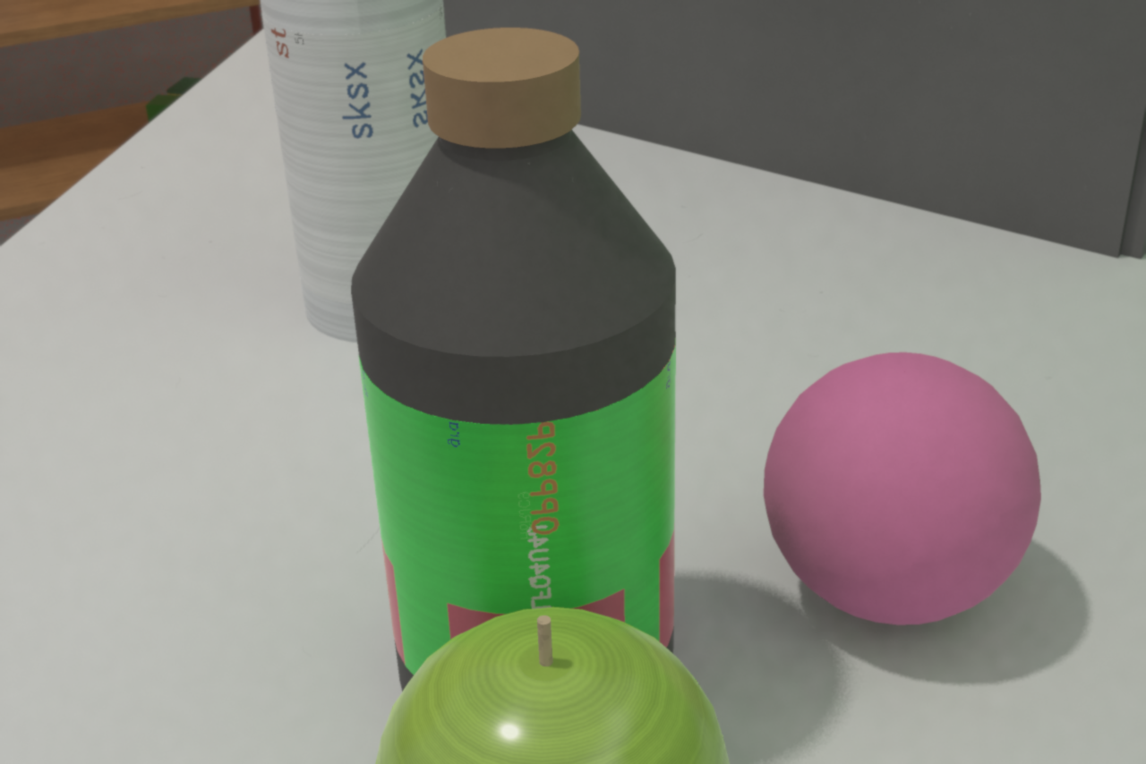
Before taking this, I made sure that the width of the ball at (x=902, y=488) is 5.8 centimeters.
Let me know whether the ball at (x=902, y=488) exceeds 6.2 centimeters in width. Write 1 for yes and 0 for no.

0

